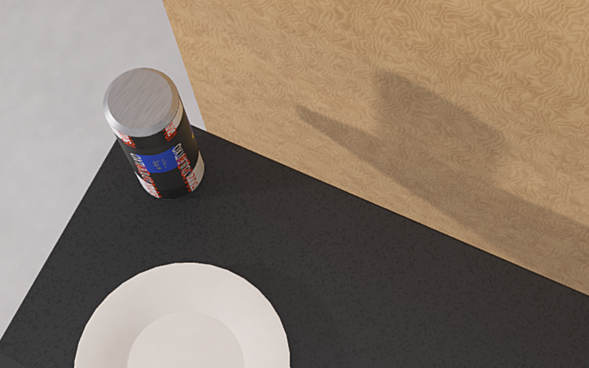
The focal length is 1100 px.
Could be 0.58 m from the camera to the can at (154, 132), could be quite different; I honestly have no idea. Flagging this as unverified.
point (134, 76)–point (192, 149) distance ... 0.083 m.
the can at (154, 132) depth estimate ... 0.765 m.
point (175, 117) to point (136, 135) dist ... 0.029 m.
